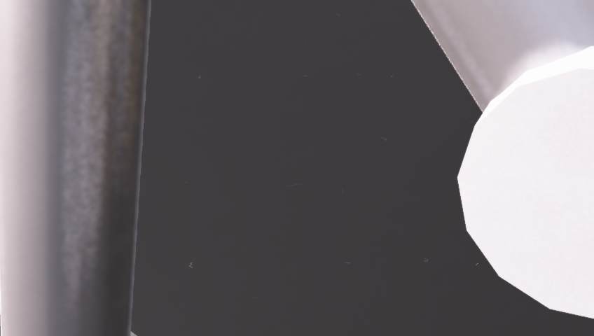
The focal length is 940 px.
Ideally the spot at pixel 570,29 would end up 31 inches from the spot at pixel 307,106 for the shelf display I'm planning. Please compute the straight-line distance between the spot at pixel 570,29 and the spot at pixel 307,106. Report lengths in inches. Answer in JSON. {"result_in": 28.6}
